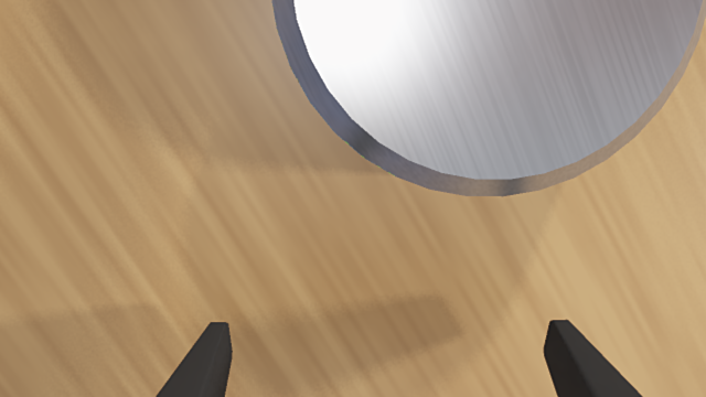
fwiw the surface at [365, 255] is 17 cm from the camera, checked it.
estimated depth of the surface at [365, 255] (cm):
17
